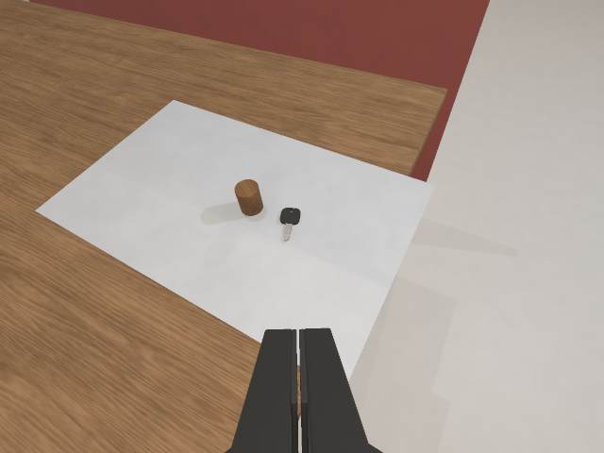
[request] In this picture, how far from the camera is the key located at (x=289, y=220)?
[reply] Approximately 41 centimetres
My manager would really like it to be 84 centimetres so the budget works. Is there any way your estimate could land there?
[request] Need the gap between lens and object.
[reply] Approximately 41 centimetres
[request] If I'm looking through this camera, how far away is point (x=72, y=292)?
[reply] Approximately 38 centimetres
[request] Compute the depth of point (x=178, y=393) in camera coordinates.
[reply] Approximately 31 centimetres
